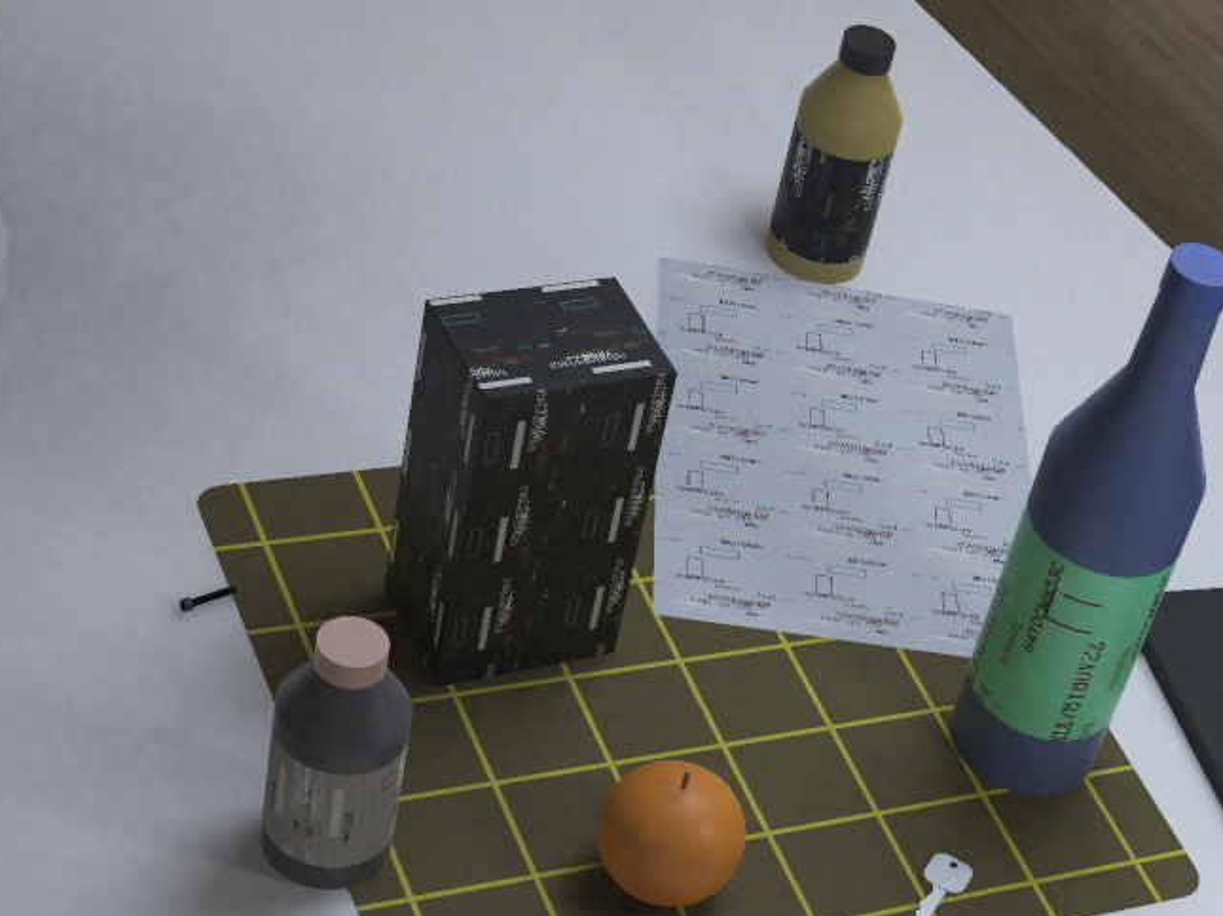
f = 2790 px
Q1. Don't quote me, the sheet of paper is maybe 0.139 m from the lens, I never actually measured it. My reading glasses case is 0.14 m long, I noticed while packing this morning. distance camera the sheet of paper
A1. About 1.523 m.

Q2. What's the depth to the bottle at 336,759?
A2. About 1.172 m.

